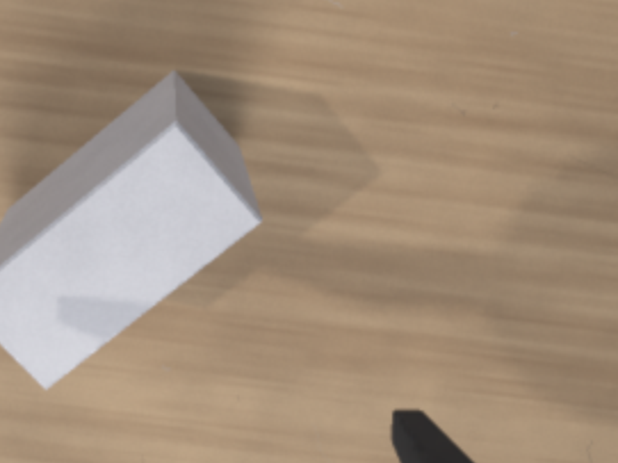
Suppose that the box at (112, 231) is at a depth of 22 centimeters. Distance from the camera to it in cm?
22
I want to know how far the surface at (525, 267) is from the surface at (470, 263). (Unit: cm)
2
